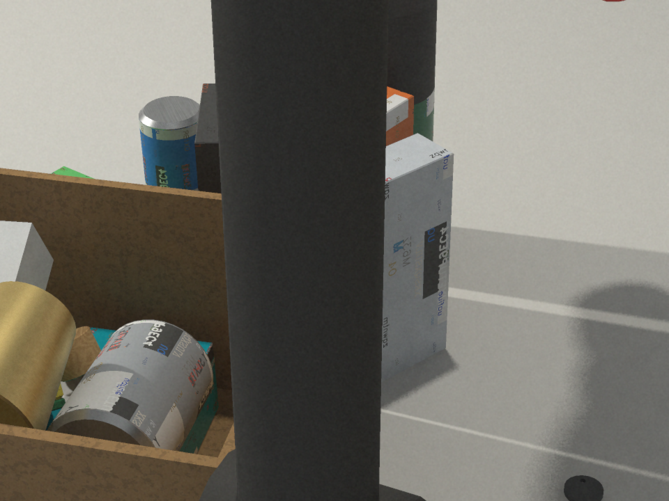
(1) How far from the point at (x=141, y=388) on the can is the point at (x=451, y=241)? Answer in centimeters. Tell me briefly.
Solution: Roughly 44.5 cm in a straight line.
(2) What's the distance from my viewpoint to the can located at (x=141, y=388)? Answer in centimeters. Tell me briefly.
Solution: That's 82.4 cm.
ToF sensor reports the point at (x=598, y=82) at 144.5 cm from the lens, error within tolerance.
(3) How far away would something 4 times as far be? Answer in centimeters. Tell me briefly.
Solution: Going by the figure you gave, it's 578 cm.
